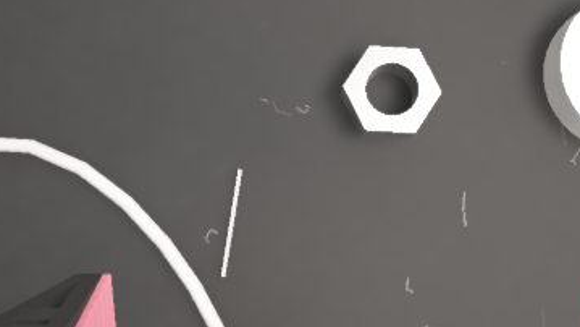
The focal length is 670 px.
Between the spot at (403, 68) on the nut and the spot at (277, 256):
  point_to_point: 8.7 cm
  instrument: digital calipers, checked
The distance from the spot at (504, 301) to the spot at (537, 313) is 1.3 cm.
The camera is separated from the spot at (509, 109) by 26.6 cm.
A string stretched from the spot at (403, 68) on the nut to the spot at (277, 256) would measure 8.7 cm.
